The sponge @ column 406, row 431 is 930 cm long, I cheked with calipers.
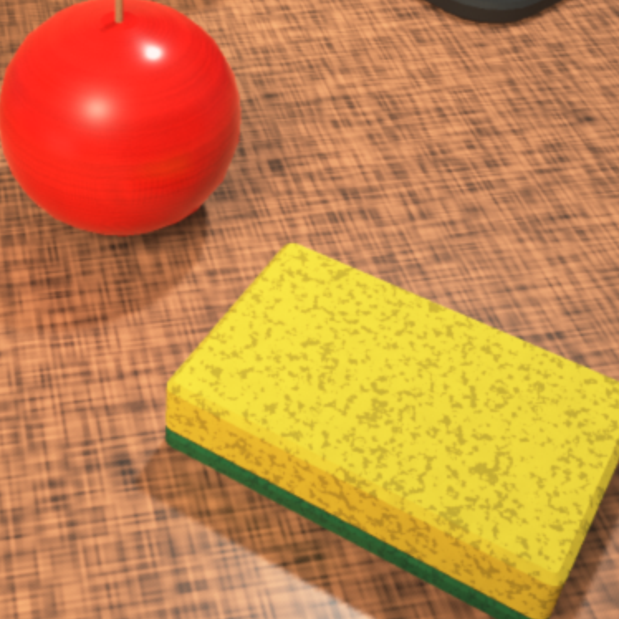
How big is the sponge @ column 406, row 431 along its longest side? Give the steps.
930 cm can't be right, so I'll go by the picture.
Depth ≈ 29.6 cm
Edges: (200, 344), (592, 516)
Span in the image = √((592 − 200)² + (516 − 344)²) = 428 px
Focal length ≈ 1190 px
Actual span = depth × span in the image ÷ focal length = 29.6 × 428 ÷ 1190 = 10.6 cm
